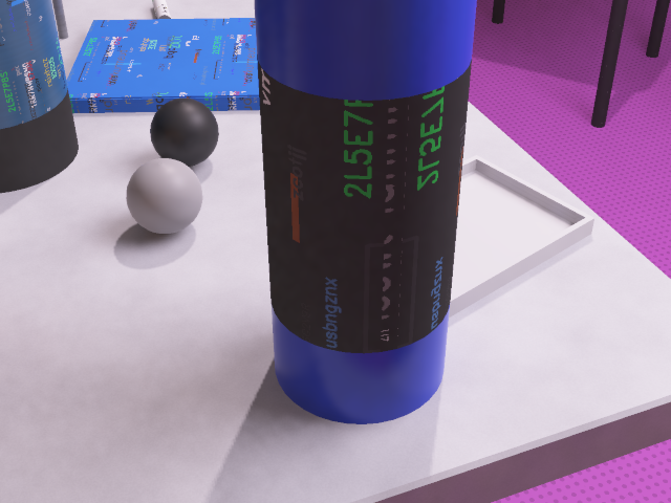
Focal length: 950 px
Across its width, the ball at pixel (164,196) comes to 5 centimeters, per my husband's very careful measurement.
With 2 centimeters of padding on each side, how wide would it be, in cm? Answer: 9
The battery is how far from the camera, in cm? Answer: 95
